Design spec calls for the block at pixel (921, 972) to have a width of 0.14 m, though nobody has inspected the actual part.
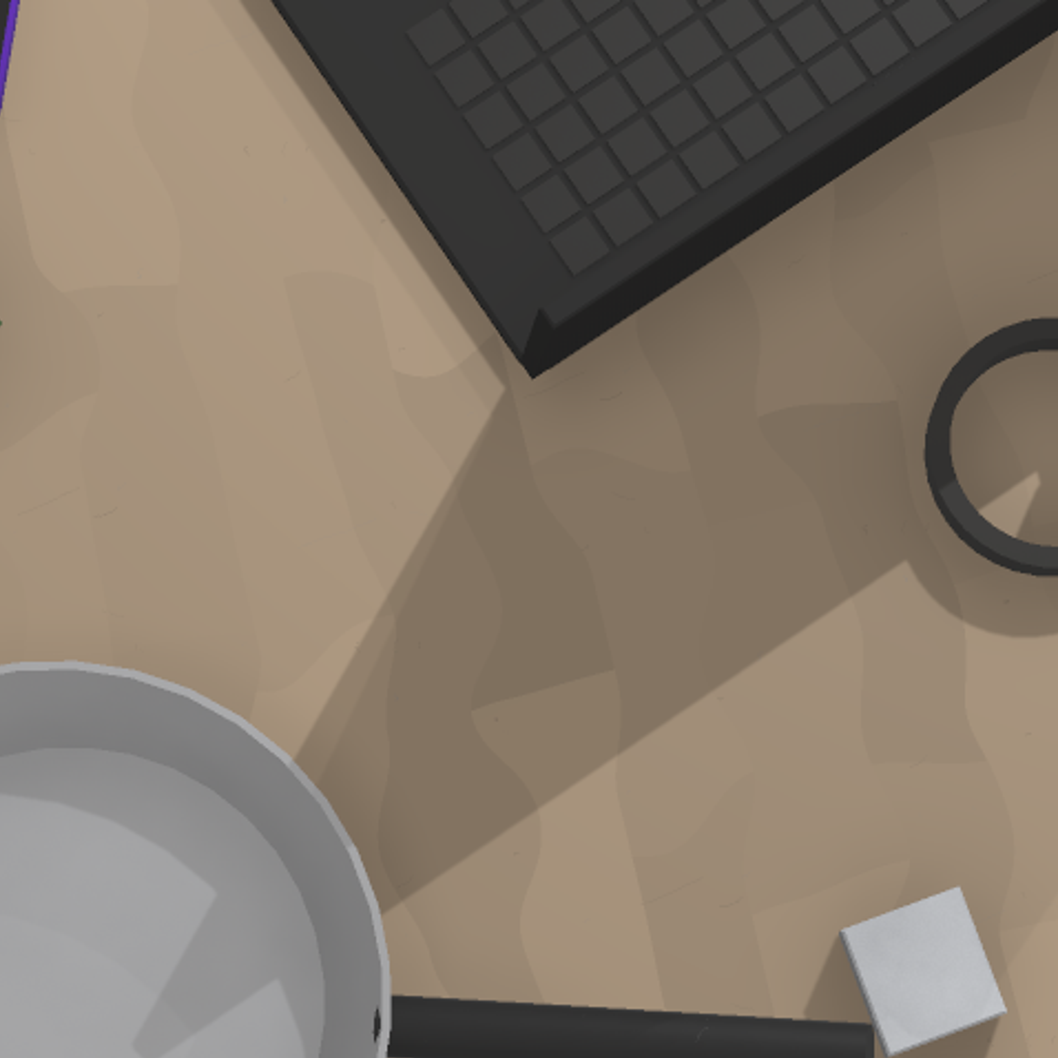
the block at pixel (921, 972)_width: 0.05 m.
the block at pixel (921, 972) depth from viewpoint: 1.33 m.
